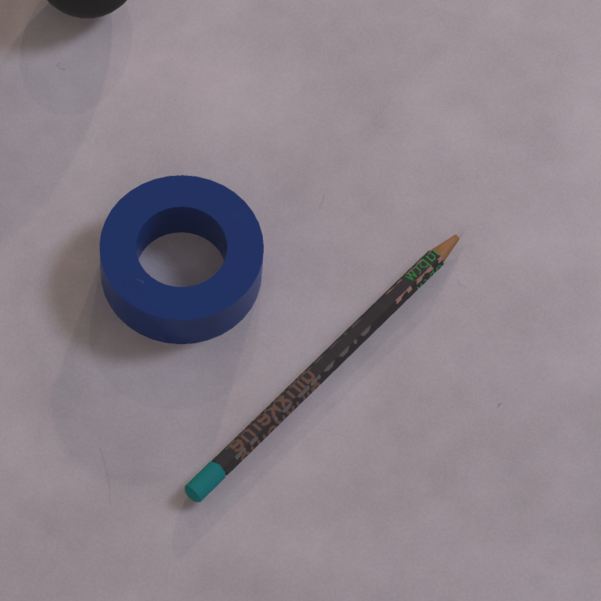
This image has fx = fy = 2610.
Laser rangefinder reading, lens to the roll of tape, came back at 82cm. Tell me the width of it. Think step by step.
Distance from the camera = 82.0 cm, as given
Opposite edges: (100, 259), (262, 259)
Span in pixels = 262 − 100 = 162 px
Actual span = distance from the camera × span in pixels / focal length = 82.0 × 162 / 2610 = 5.1 cm
